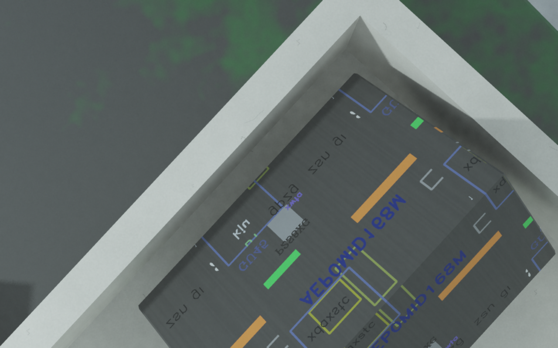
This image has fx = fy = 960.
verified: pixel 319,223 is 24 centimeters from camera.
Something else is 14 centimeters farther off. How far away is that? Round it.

38 centimeters

